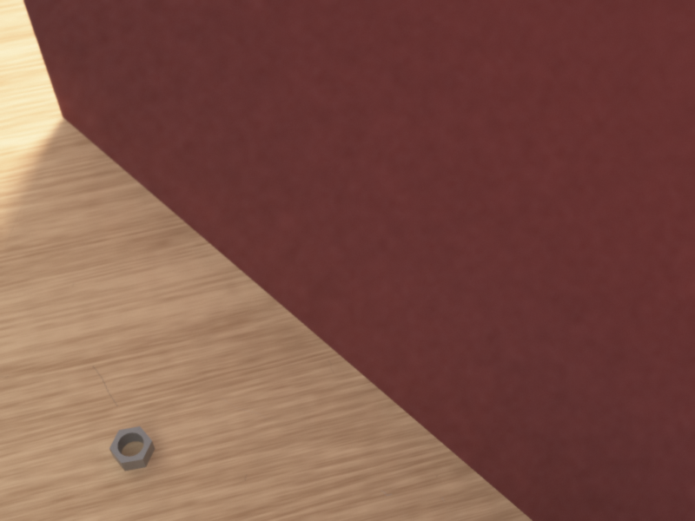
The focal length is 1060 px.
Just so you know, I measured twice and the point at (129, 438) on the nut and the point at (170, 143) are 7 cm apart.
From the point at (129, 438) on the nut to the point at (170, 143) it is 7 cm.
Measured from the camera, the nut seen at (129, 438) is 24 cm away.
